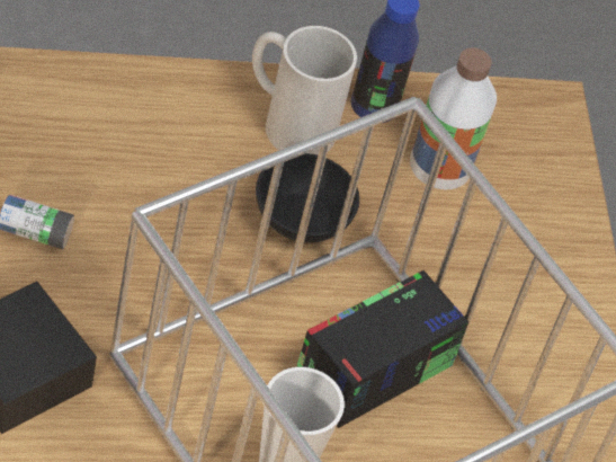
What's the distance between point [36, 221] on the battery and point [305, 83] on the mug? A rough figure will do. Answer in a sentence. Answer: The Euclidean distance from point [36, 221] on the battery to point [305, 83] on the mug measures 0.3 m.
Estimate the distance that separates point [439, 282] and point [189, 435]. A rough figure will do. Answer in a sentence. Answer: Going straight from point [439, 282] to point [189, 435] covers 0.3 m.
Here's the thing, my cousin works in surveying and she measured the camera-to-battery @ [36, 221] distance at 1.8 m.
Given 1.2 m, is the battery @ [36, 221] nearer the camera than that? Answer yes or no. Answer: No.
